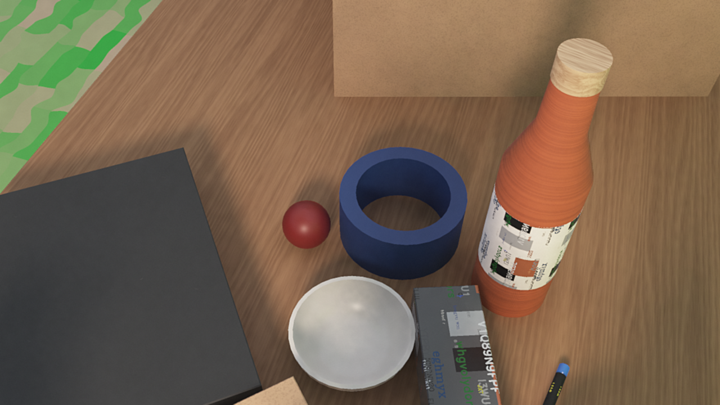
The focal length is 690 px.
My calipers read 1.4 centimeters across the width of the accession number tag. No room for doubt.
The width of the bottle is 5.8 centimeters.
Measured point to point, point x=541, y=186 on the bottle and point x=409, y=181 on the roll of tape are 18.6 centimeters apart.
